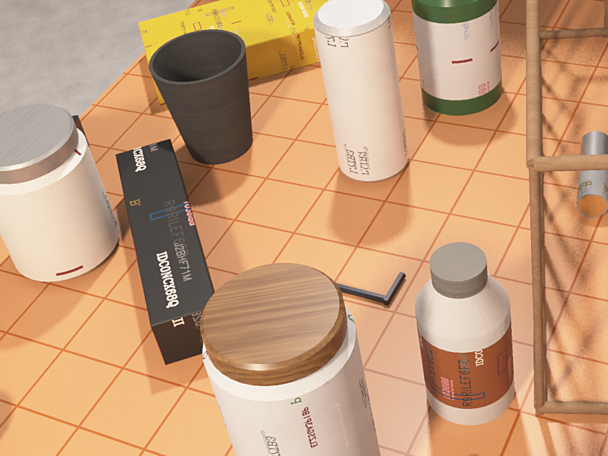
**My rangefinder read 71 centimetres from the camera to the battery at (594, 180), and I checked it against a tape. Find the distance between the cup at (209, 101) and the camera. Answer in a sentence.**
It's 78 centimetres away.

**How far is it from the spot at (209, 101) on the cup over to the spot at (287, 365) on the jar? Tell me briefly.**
35.7 centimetres

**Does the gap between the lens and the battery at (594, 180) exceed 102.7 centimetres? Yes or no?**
No.

